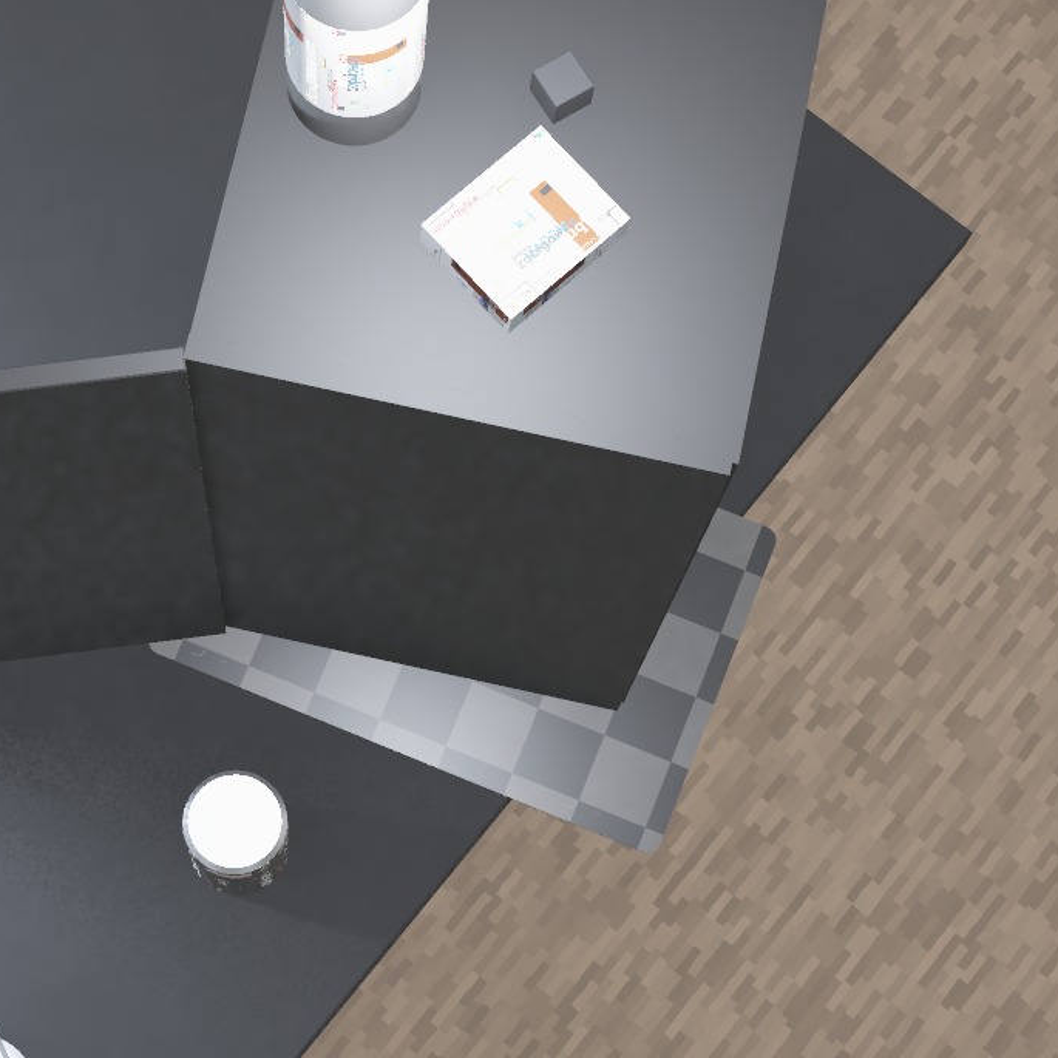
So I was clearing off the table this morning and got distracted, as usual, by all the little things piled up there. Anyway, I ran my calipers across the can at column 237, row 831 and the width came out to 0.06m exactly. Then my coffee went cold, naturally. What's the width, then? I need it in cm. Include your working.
Actual span ~ 6.0 cm (as stated)
So the width is 6.0 cm.
